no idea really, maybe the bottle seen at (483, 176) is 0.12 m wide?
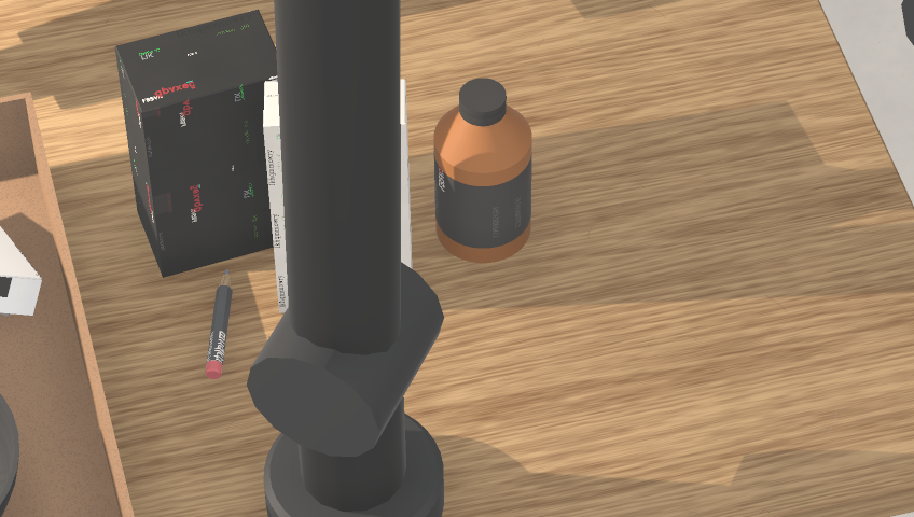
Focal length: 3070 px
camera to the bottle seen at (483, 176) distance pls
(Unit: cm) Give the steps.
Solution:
Real size: about 6.2 cm
Endpoints: (434, 170), (530, 170)
Apparent size = 530 - 434 = 96 px
Depth = focal length * real size / apparent size = 3070 * 6.2 / 96 = 198.3 cm
